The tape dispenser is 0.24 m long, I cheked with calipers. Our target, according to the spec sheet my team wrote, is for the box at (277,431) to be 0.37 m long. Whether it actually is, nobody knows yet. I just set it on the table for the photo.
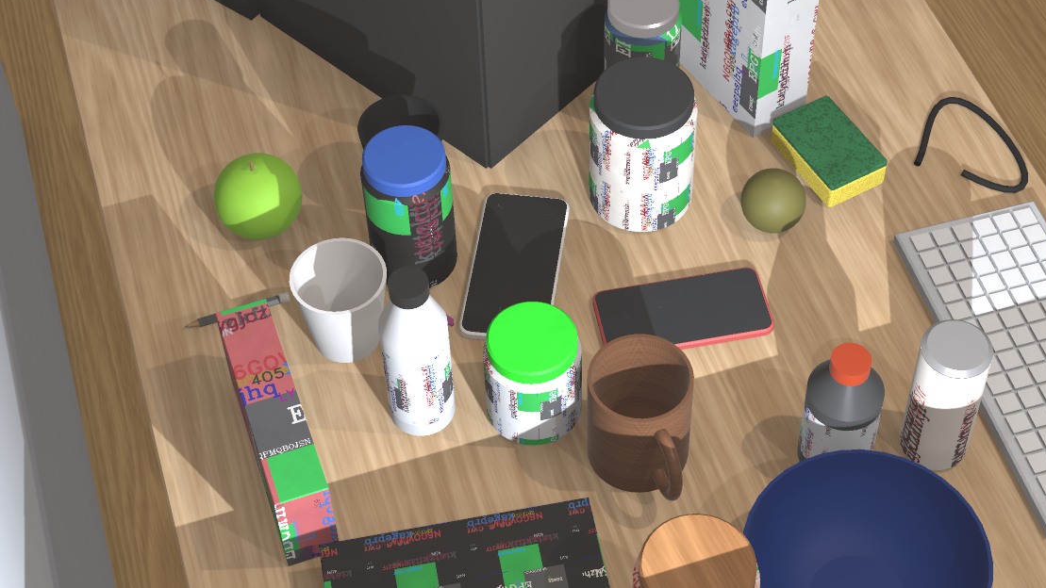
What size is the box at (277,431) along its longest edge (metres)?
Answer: 0.2 m.
